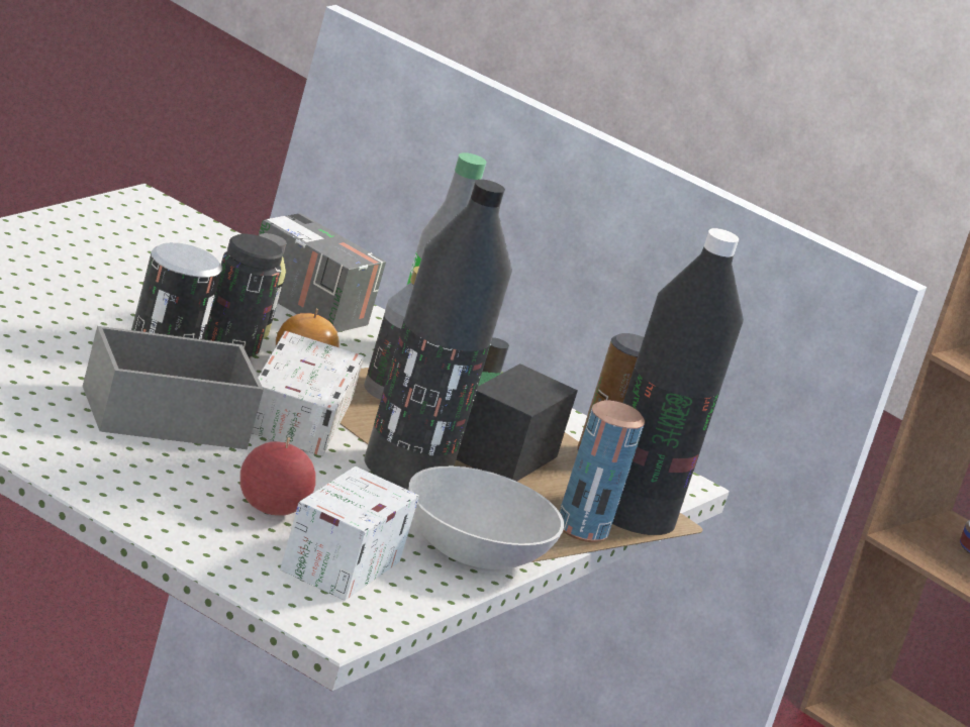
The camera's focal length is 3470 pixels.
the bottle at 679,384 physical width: 0.09m
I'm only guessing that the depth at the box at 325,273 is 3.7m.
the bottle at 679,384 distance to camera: 3.39m
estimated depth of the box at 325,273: 3.71m
